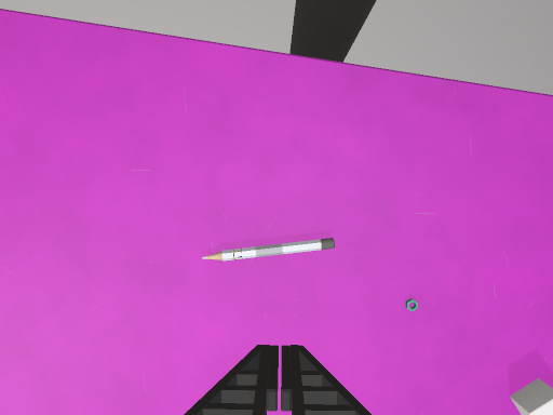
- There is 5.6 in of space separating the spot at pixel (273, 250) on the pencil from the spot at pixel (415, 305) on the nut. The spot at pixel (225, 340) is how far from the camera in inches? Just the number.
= 16.4
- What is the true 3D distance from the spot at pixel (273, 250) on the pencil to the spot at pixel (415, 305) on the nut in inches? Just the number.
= 5.6
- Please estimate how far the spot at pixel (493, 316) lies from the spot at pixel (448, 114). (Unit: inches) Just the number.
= 7.6
